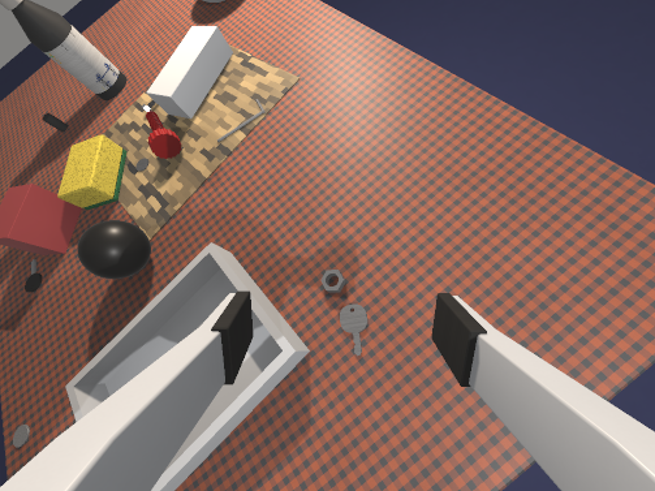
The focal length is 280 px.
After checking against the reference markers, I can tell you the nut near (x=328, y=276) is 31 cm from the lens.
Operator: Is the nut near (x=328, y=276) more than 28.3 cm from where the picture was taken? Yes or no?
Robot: yes
